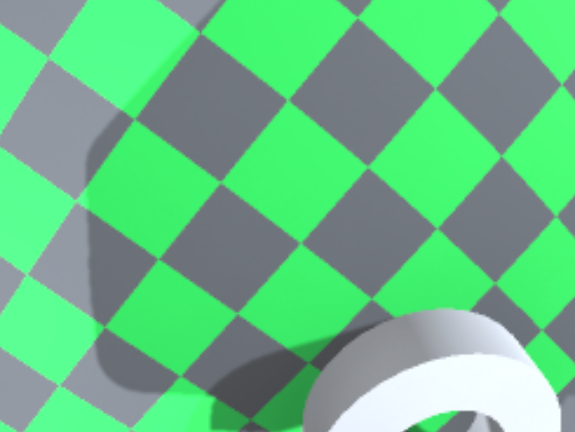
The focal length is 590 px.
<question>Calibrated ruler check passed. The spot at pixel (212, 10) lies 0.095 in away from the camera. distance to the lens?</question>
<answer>Roughly 4.1 in. The 0.095 in figure must have the wrong number or unit.</answer>
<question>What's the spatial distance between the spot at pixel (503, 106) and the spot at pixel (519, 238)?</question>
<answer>1.2 in</answer>
